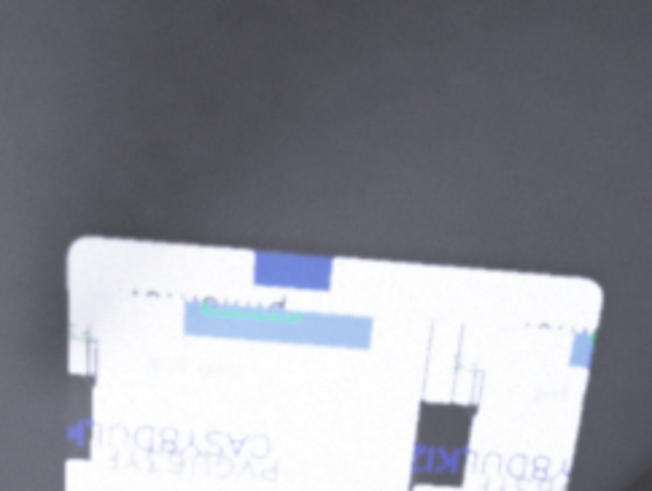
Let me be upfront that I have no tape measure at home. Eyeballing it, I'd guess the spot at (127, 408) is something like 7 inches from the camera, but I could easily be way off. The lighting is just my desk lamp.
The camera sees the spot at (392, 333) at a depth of 5 inches.
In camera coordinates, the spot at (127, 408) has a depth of 5 inches.
